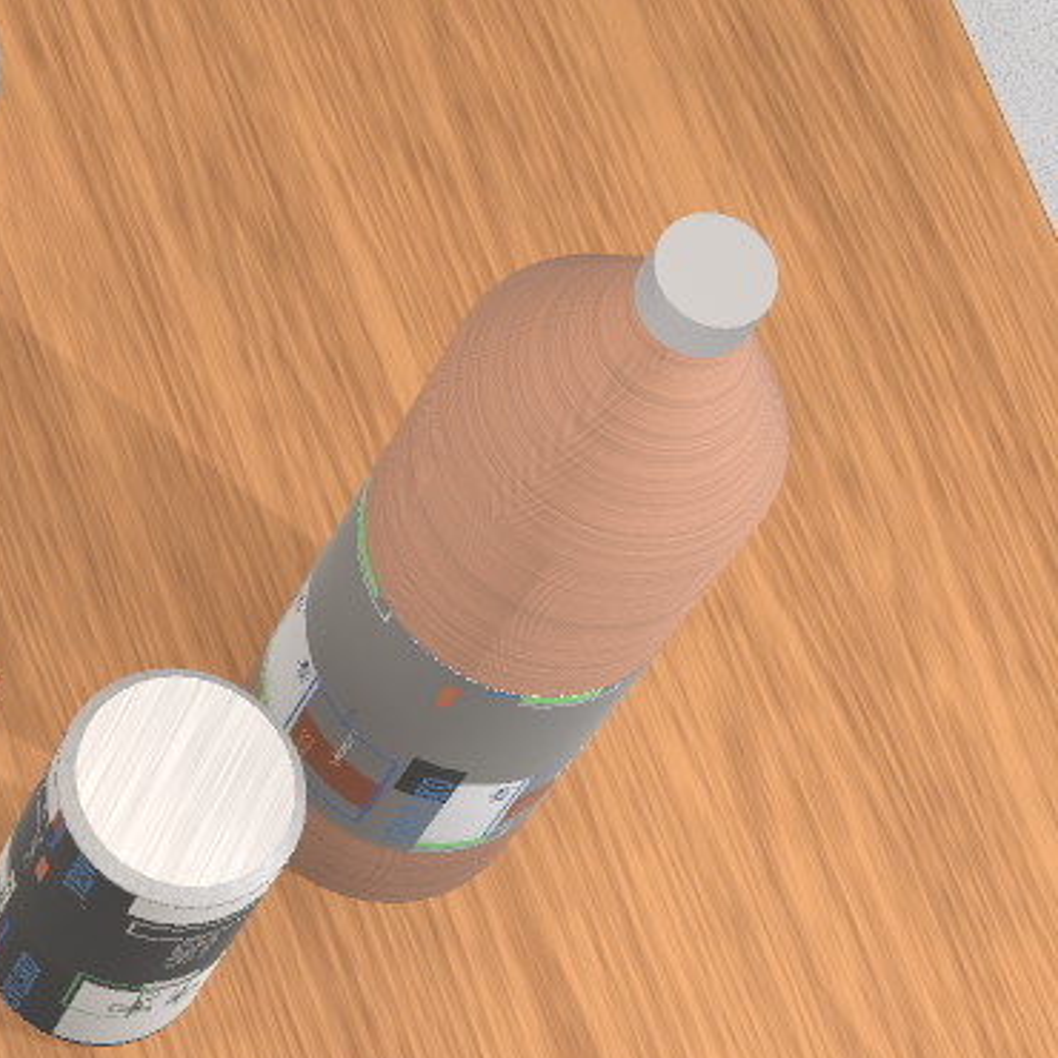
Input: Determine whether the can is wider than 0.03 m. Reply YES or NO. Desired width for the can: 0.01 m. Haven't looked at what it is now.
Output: YES
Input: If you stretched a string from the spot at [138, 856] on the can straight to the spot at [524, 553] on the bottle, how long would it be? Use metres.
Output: 0.14
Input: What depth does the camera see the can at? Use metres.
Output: 1.34
